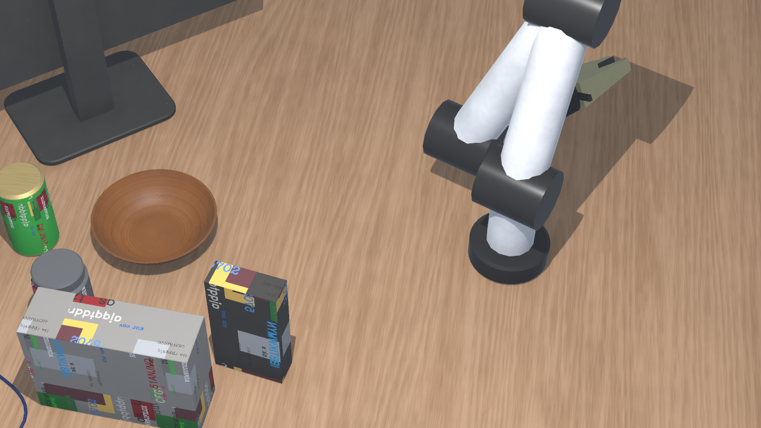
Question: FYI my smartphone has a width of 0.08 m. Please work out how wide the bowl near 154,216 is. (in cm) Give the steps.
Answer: Depth: about 171.4 cm
Edges: (91, 228), (216, 207)
Apparent span = sqrt((216 - 91)^2 + (228 - 207)^2) = 127 px
Focal length: about 1270 px
True span = depth * apparent span / focal length = 171.4 * 127 / 1270 = 17.1 cm
